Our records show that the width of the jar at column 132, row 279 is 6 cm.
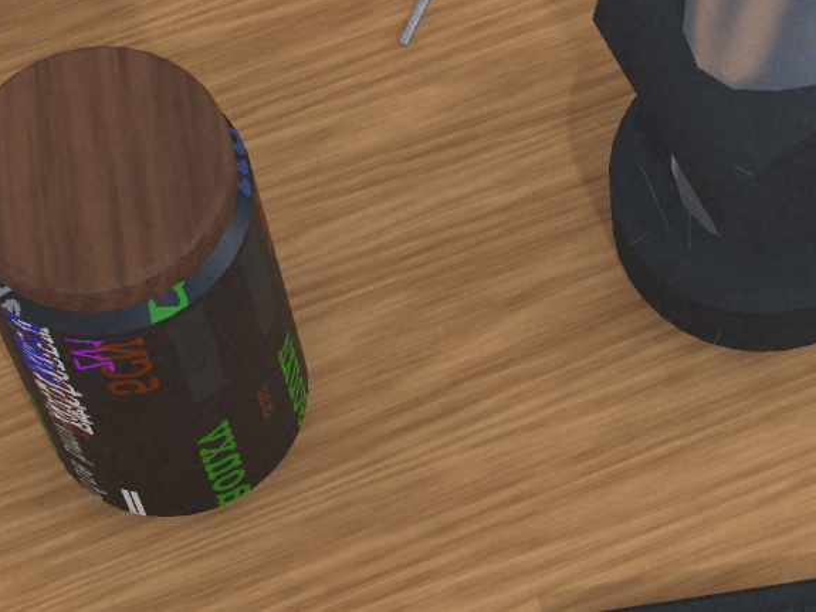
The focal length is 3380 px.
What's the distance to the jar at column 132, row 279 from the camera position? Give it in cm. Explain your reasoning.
Physical span = 6.0 cm, as given
Opposite edges: (2, 339), (266, 222)
Span in the image = sqrt((266 - 2)^2 + (339 - 222)^2) = 289 px
Distance = focal length * physical span / span in the image = 3380 * 6.0 / 289 = 70.2 cm
